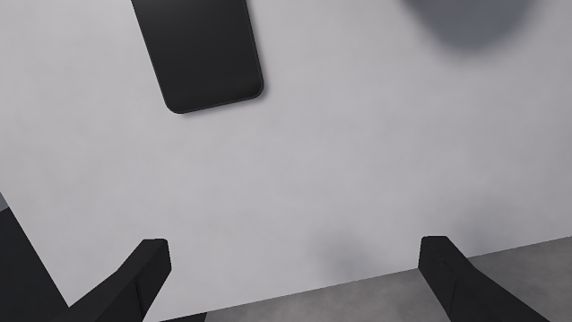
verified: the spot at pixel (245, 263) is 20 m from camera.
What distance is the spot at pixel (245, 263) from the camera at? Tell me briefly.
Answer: 20 m can't be right. It looks like about 0.289 m.
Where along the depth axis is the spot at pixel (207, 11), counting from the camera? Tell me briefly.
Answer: It's roughly 0.212 m from the lens.
